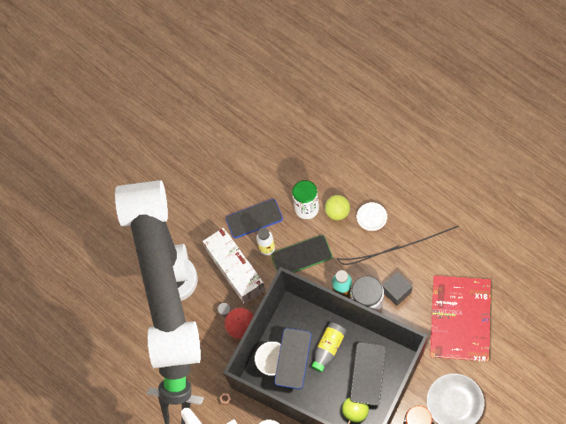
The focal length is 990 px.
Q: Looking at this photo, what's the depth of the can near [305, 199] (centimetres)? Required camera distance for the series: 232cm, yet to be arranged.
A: approx. 259cm
